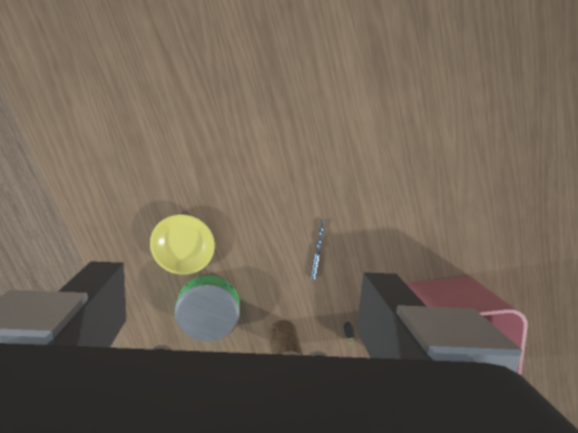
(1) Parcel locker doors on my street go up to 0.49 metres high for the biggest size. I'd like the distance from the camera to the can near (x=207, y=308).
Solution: about 0.445 metres
